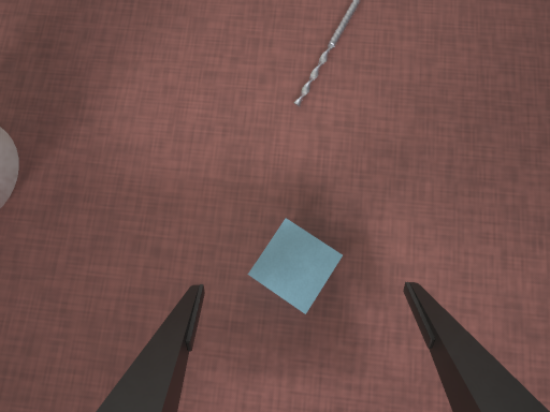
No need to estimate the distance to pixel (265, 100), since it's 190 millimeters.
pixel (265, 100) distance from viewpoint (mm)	190
